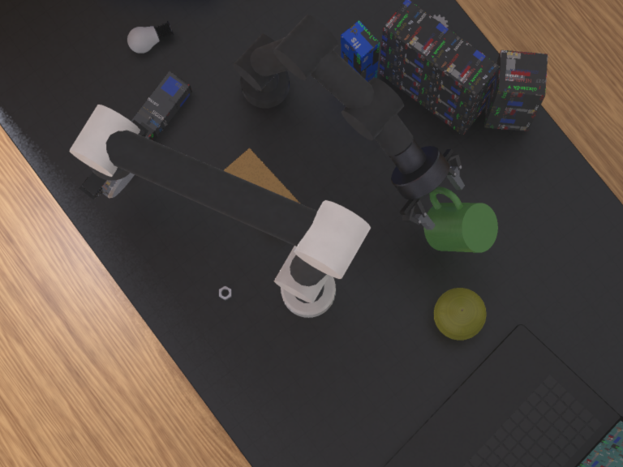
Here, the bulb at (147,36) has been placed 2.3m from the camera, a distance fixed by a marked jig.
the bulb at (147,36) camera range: 2.3m
